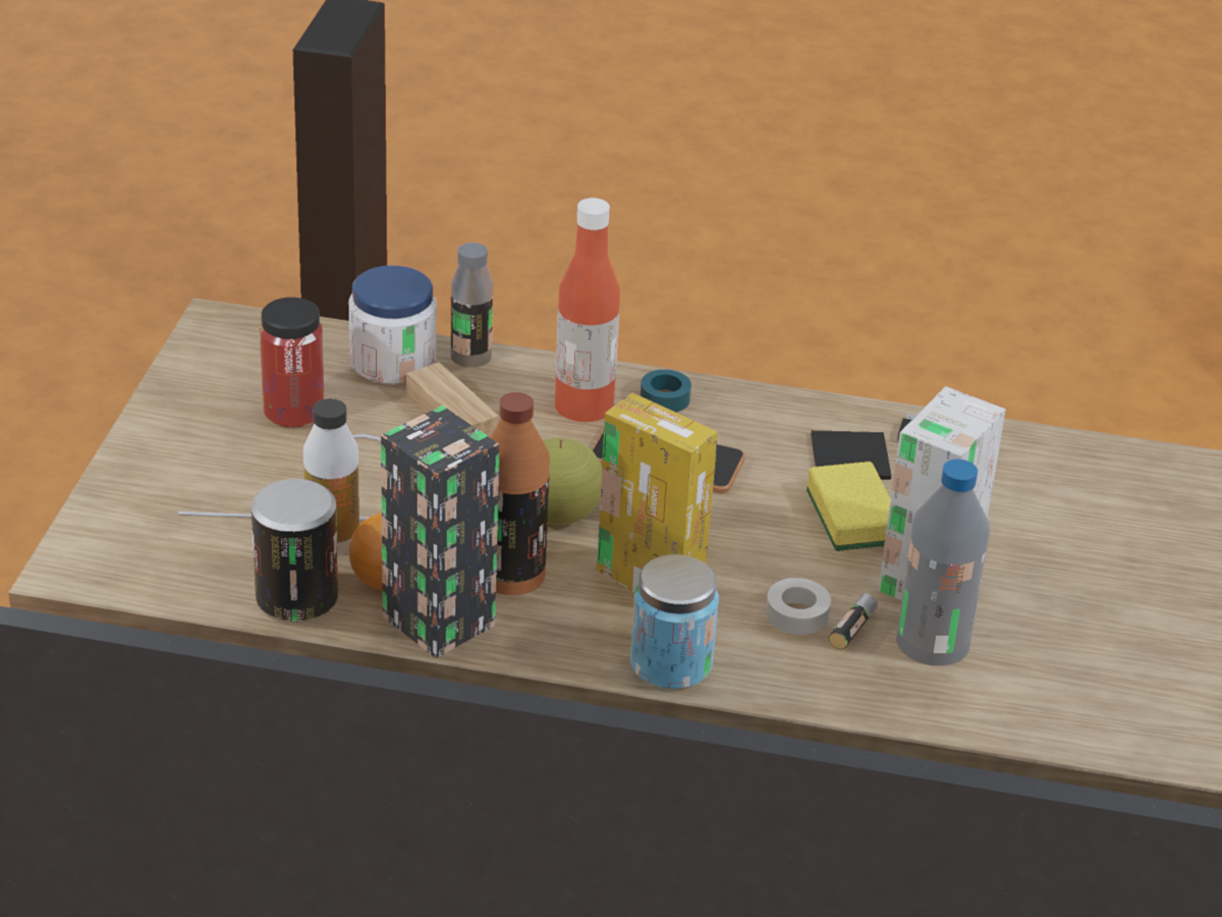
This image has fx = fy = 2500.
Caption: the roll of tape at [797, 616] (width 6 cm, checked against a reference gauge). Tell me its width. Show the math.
Physical size ≈ 6.0 cm (your figure)
No estimate is needed, so the answer is 6.0 cm.
